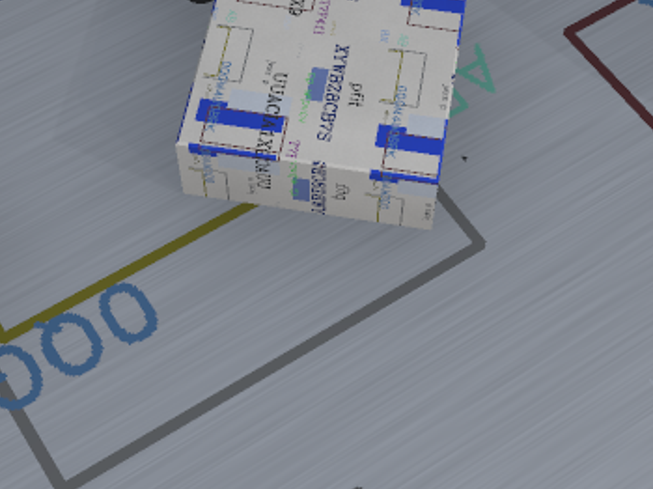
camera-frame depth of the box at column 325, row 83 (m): 0.386
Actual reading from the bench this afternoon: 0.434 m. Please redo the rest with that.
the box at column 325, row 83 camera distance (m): 0.434
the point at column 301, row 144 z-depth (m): 0.422
